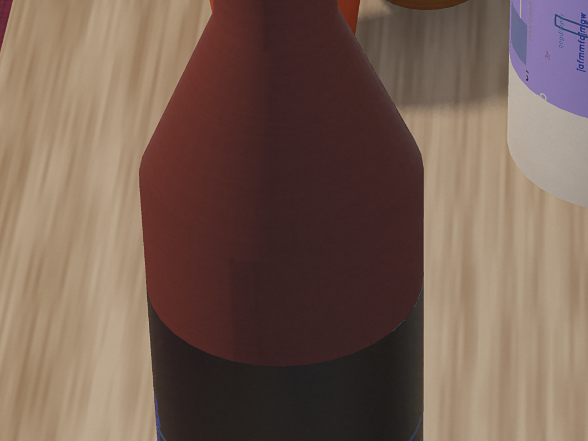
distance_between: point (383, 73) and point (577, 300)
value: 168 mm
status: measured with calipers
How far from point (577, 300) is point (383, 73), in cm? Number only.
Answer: 16.8
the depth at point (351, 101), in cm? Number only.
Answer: 89
